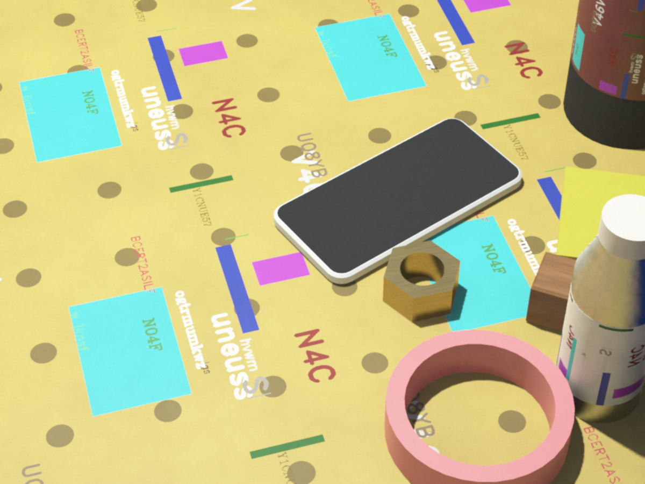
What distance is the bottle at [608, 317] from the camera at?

68.6 centimeters.

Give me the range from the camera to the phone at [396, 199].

84.6 centimeters.

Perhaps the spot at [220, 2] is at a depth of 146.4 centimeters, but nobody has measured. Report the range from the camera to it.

98.8 centimeters.

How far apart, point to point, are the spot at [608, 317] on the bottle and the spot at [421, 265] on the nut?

14.9 centimeters.

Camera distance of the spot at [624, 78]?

84.7 centimeters.

